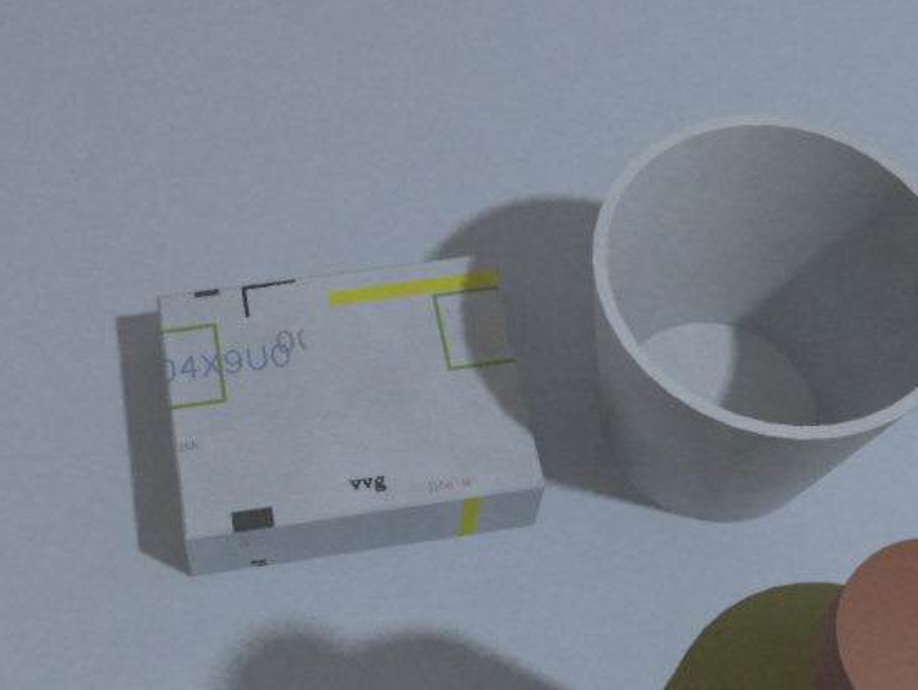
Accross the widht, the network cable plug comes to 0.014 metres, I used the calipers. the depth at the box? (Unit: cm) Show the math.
Actual span ≈ 8.7 cm
Edges: (172, 437), (519, 385)
Apparent span = √((519 − 172)² + (437 − 385)²) = 351 px
Focal length ≈ 1620 px
Distance = focal length × actual span ÷ apparent span = 1620 × 8.7 ÷ 351 = 40.2 cm
